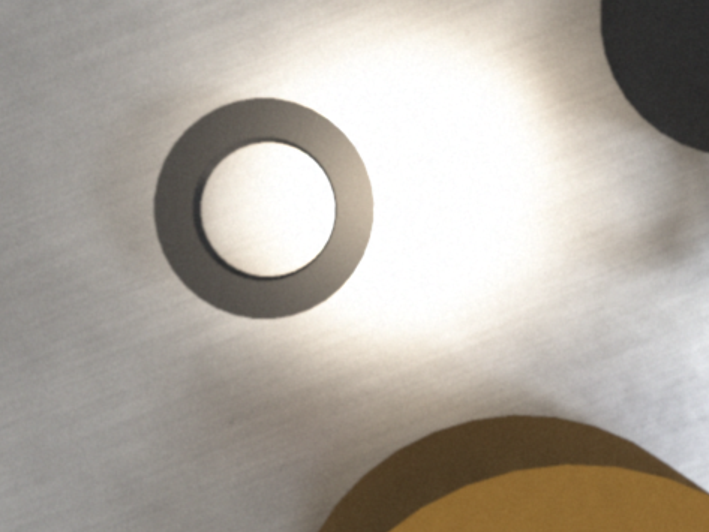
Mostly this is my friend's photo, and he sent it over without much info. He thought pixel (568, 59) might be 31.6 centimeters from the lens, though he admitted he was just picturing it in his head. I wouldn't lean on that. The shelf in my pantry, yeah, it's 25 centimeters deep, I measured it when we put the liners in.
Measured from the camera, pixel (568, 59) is 23.6 centimeters away.
